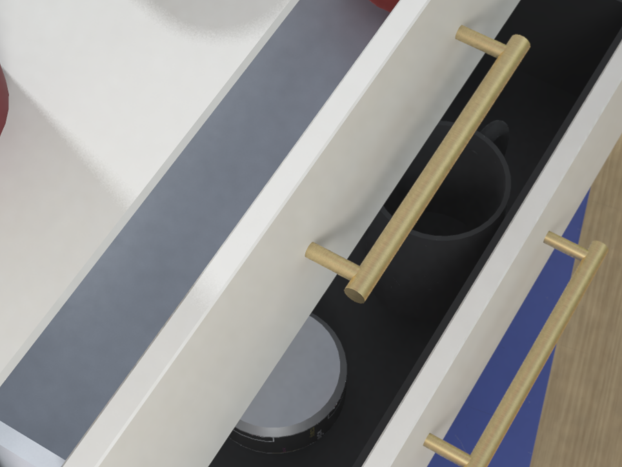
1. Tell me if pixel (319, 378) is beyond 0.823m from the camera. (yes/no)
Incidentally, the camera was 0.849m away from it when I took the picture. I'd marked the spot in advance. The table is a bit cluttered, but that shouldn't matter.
yes
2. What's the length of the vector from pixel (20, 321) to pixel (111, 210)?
Straight line: 0.065m.
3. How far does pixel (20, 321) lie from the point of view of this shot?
The depth is 0.562m.
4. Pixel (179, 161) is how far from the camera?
The depth is 0.788m.
